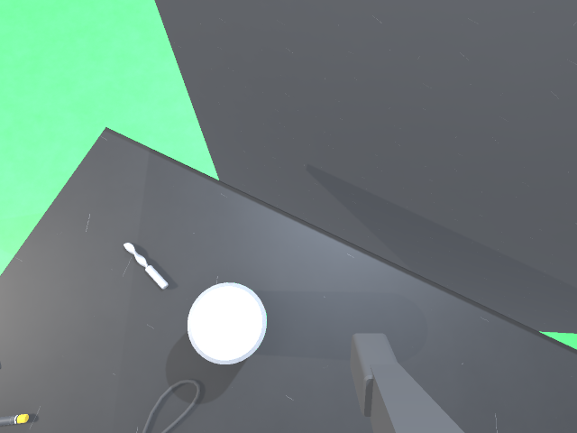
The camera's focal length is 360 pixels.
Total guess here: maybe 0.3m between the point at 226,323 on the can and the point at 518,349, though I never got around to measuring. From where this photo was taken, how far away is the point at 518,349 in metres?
0.446m
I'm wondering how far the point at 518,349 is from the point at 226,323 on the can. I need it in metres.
0.371m
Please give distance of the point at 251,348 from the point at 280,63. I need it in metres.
0.373m
